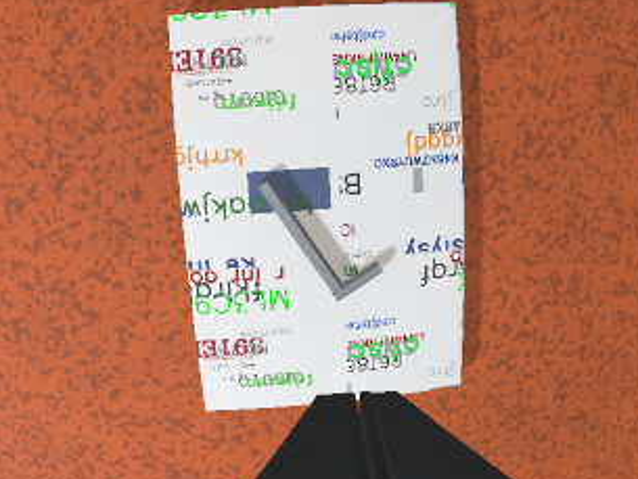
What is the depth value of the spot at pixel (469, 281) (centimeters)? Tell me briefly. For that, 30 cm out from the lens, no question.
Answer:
30 cm from the camera.
